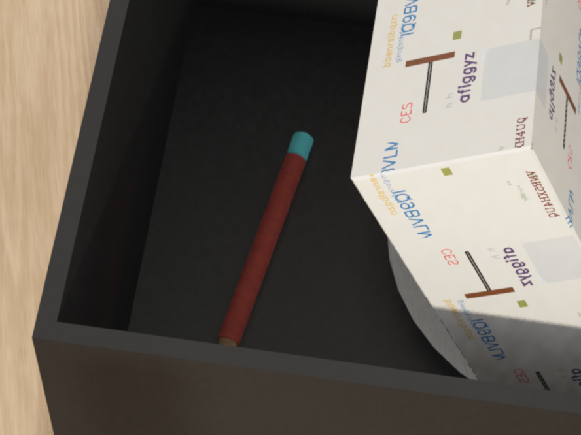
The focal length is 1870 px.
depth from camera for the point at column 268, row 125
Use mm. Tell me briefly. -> The point at column 268, row 125 has a depth from the camera of 834 mm.
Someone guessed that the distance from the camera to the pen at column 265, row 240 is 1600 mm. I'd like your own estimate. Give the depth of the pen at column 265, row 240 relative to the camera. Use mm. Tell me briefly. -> The pen at column 265, row 240 sits 795 mm from the camera.
